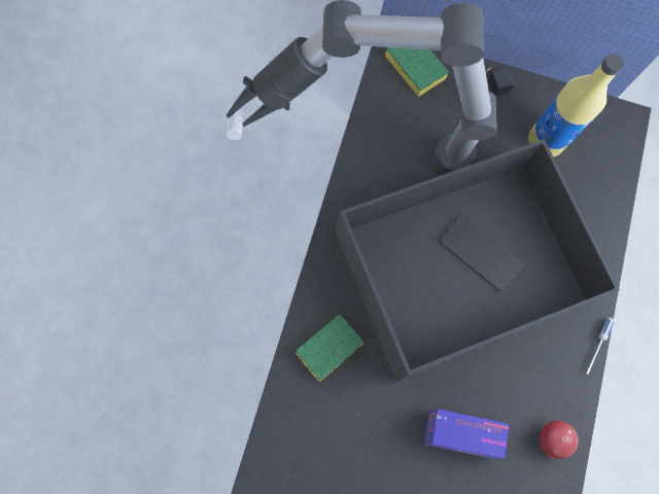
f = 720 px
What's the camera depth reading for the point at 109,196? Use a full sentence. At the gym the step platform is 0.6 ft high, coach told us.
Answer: Seen from the camera, the point at 109,196 lies at a depth of 7 ft.
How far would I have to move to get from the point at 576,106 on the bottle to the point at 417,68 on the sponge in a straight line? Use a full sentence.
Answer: The 3D distance between the point at 576,106 on the bottle and the point at 417,68 on the sponge comes to 1.1 ft.
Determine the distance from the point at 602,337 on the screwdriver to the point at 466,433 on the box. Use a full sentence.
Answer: A straight line from the point at 602,337 on the screwdriver to the point at 466,433 on the box would be 1.1 ft long.
